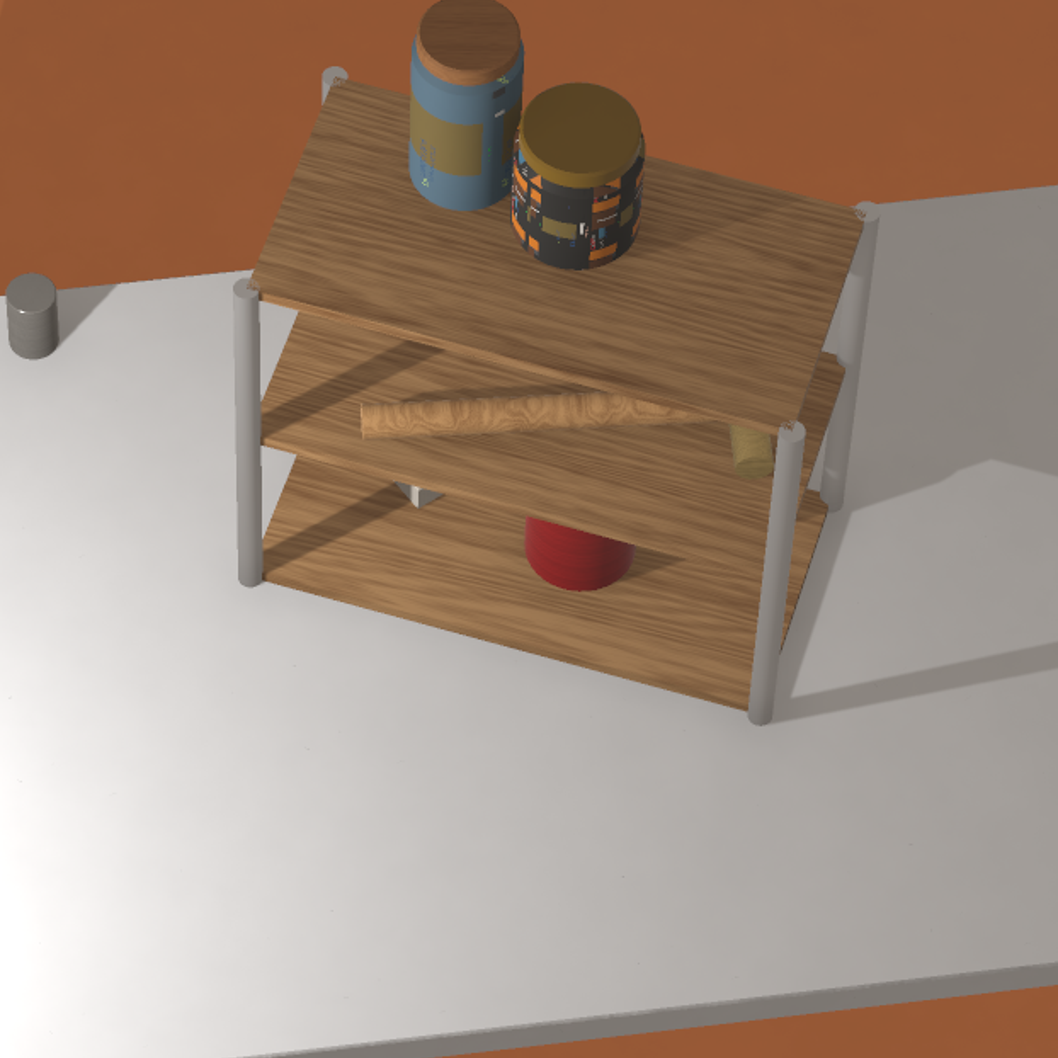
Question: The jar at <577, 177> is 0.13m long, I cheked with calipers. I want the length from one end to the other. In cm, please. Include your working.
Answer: True size ≈ 13.0 cm (your figure)
No estimate is needed, so the answer is 13.0 cm.
